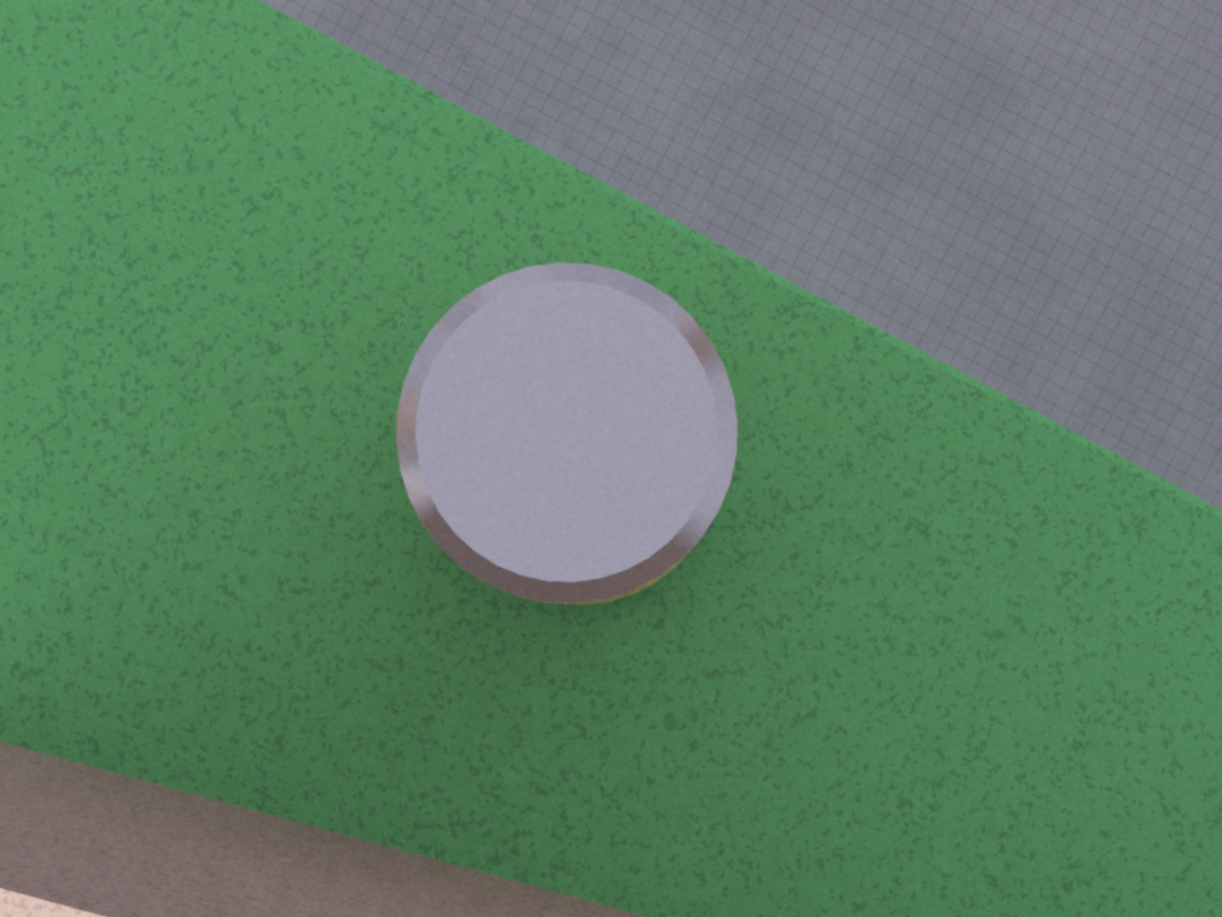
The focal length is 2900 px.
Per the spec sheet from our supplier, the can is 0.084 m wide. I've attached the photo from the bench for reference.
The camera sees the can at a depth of 0.717 m.
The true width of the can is 0.084 m.
